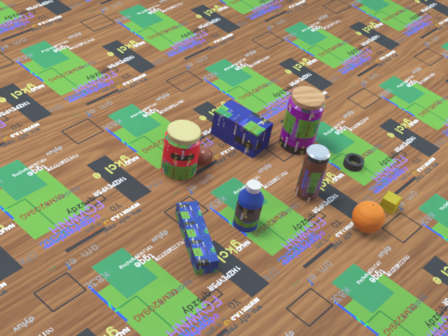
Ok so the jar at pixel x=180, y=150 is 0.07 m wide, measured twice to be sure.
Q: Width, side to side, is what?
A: 0.07 m
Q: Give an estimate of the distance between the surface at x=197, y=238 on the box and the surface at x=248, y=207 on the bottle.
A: I get 0.12 m.
